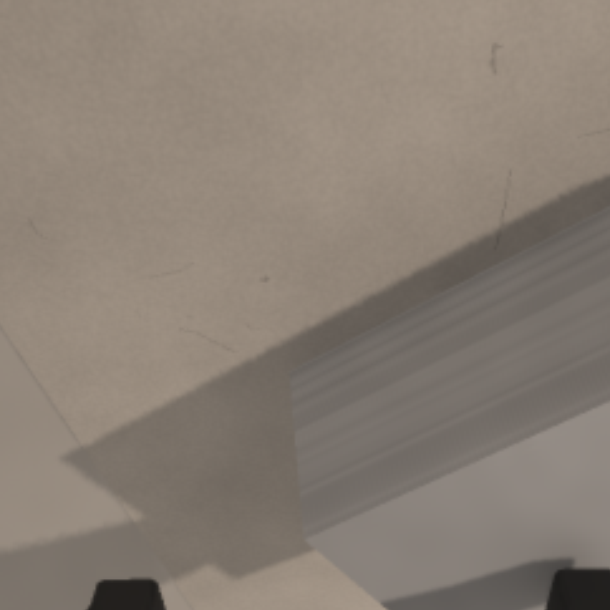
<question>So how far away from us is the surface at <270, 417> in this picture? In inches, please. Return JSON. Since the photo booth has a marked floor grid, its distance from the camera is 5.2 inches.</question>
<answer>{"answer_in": 5.2}</answer>
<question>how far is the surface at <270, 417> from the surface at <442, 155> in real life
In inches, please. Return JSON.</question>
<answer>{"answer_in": 2.2}</answer>
